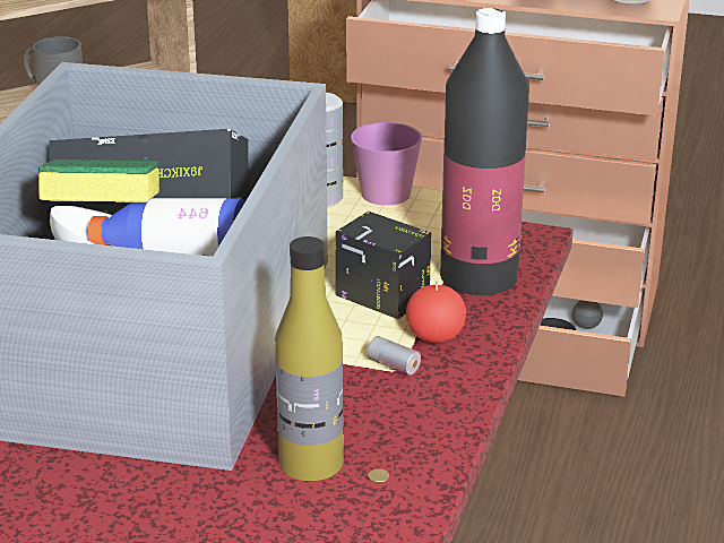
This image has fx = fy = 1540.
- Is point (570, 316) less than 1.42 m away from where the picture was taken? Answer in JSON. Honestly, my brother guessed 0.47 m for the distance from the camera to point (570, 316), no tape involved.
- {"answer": false}
